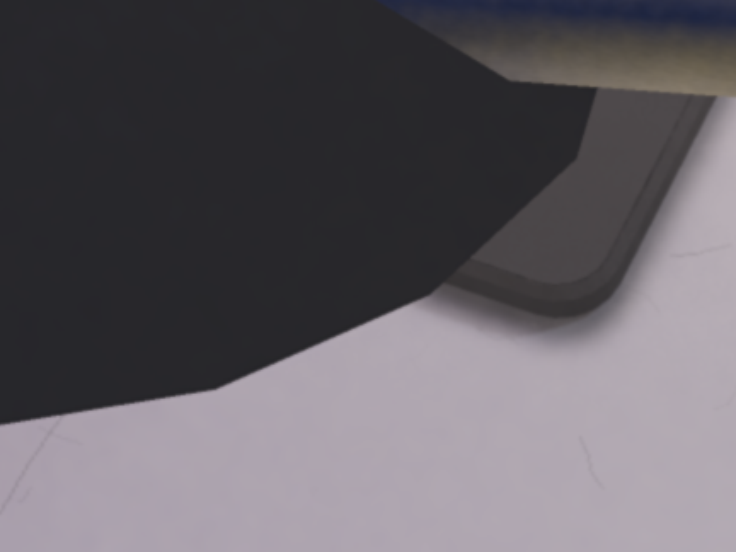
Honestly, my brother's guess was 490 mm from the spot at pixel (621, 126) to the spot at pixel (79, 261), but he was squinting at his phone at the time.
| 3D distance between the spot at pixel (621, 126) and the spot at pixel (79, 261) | 413 mm. |
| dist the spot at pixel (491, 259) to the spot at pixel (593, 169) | 23 mm. |
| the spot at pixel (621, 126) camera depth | 924 mm. |
